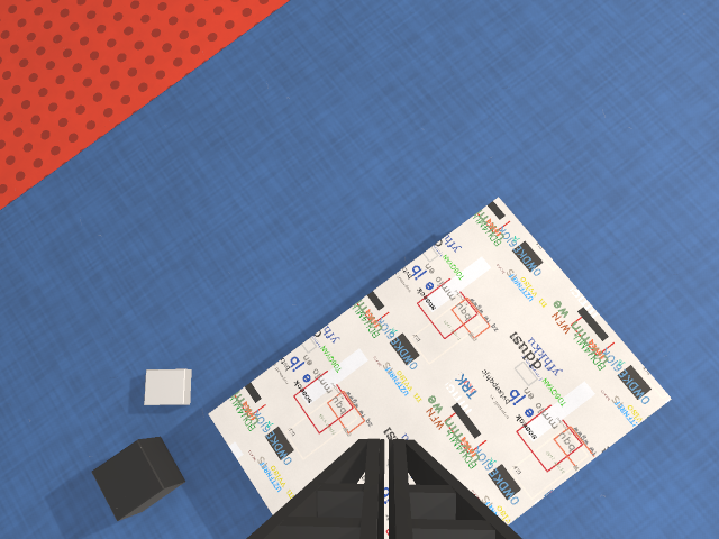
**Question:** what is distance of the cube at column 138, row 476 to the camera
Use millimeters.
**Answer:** Roughly 386 millimetres.

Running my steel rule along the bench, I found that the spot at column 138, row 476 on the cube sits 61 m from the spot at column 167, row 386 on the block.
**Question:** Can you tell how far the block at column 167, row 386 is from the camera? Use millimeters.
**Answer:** It's 420 millimetres away.

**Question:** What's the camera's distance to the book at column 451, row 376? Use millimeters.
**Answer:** Its depth is about 377 millimetres.

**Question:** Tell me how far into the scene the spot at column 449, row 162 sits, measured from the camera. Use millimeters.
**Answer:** Its depth is about 443 millimetres.

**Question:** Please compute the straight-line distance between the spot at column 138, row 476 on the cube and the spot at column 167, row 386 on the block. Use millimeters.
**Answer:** 61 m can't be right. It looks like about 61 millimetres.

